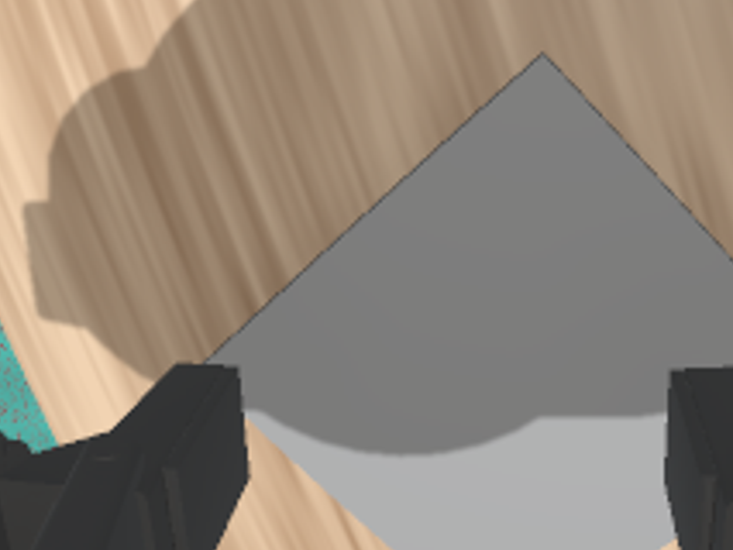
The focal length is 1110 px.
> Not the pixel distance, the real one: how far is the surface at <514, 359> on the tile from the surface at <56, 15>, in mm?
About 95 mm
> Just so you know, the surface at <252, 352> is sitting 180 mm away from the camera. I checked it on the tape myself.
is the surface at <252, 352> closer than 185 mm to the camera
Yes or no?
Yes
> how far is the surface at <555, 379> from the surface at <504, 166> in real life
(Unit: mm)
About 36 mm
